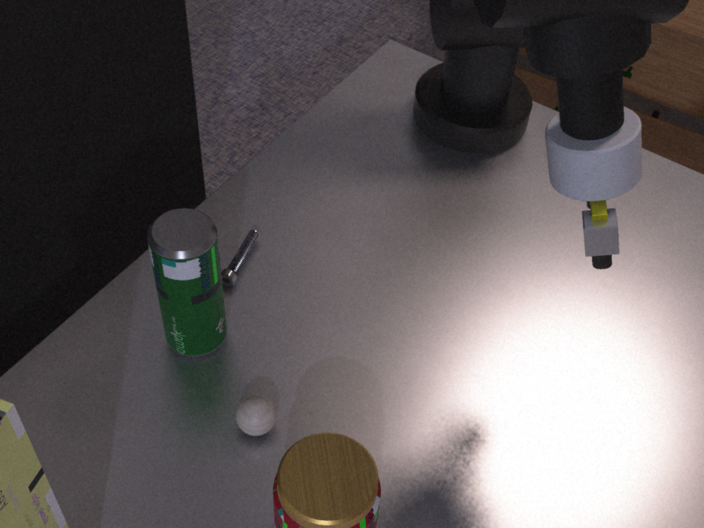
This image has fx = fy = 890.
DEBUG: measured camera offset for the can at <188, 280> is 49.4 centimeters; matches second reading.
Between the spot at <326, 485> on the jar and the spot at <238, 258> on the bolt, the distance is 21.3 centimeters.
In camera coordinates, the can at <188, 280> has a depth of 49.4 centimeters.
